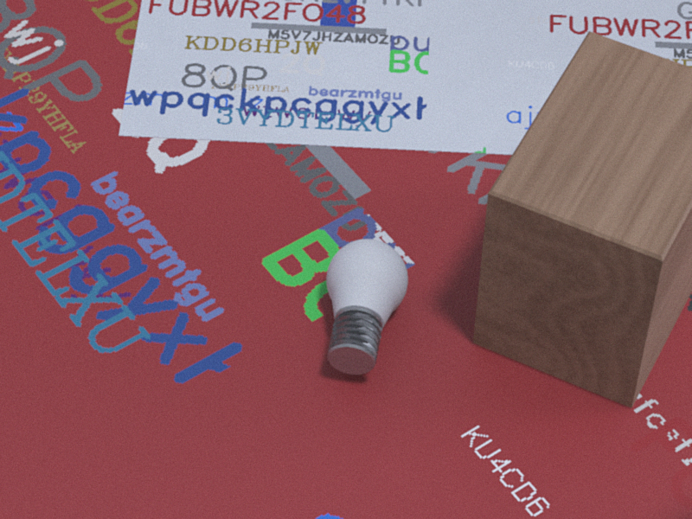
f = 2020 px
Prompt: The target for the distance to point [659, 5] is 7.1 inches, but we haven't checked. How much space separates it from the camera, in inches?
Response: About 26.1 inches

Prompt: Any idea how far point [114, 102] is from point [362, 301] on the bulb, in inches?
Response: About 4.8 inches

